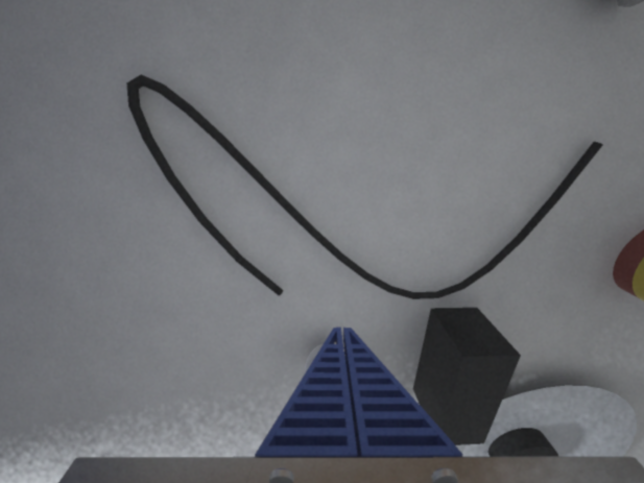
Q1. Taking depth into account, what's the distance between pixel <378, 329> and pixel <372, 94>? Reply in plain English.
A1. It comes to 17.6cm.

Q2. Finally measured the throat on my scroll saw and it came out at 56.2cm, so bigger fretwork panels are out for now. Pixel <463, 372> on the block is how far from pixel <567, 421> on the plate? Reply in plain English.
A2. Looks like 22.3cm.

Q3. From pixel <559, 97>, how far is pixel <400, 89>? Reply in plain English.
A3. Close to 9.9cm.

